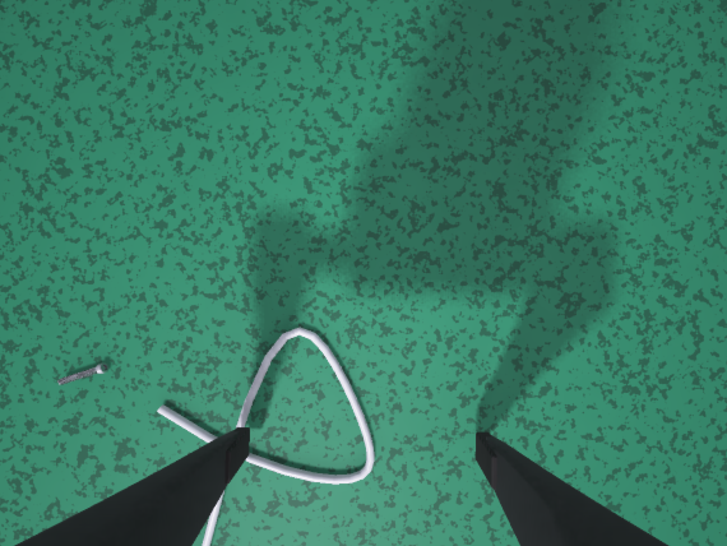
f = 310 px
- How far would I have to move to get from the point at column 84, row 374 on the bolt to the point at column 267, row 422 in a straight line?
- ~84 mm
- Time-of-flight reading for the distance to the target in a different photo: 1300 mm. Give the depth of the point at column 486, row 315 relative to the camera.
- ~143 mm
